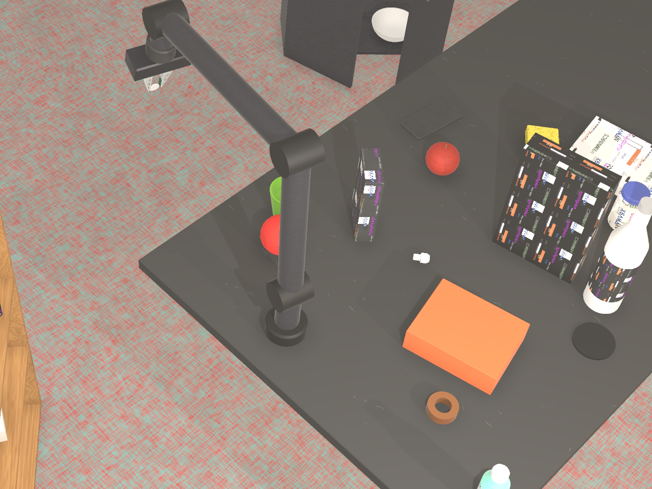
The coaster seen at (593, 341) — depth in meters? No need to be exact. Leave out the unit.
2.2

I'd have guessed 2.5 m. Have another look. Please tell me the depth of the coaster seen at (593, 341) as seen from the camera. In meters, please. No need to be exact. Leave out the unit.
2.2

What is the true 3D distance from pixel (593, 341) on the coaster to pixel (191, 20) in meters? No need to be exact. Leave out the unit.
2.3

